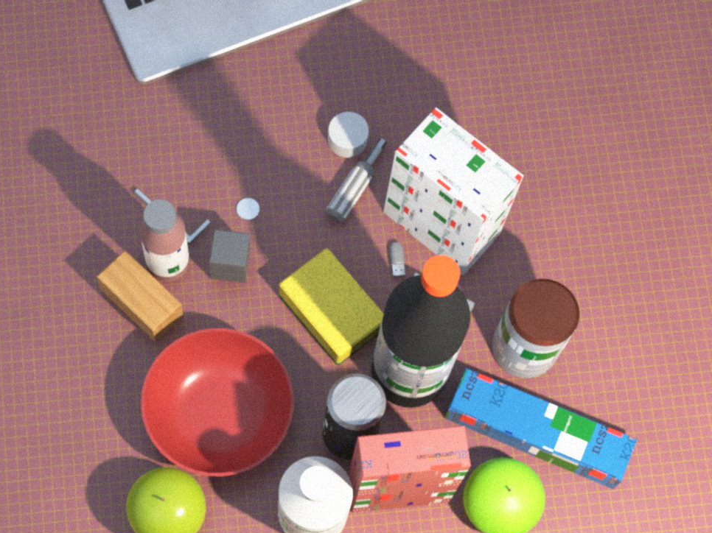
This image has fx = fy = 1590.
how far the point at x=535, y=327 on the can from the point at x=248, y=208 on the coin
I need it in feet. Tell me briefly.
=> Around 1.1 ft, point to point.
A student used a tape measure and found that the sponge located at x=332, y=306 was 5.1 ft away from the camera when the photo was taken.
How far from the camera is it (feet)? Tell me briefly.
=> That's given as 5.1 ft.
